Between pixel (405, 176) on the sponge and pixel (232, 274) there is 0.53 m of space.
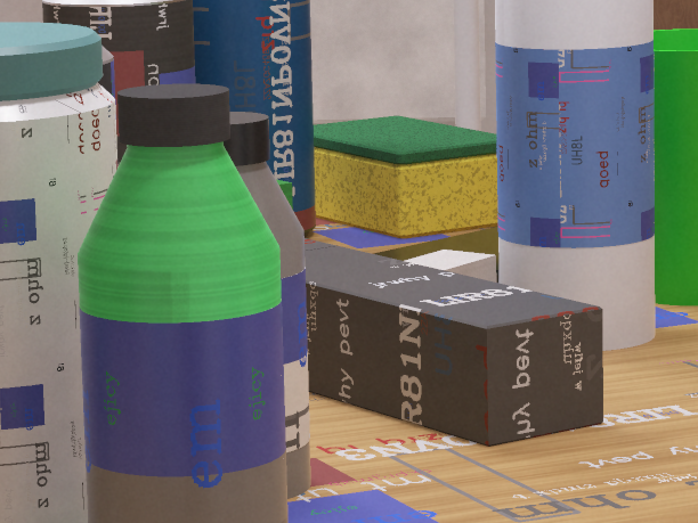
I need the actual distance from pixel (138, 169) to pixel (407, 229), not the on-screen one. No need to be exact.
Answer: The straight-line distance between pixel (138, 169) and pixel (407, 229) is 0.53 m.
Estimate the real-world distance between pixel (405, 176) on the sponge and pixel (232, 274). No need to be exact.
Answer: Between pixel (405, 176) on the sponge and pixel (232, 274), the distance is 0.53 m.
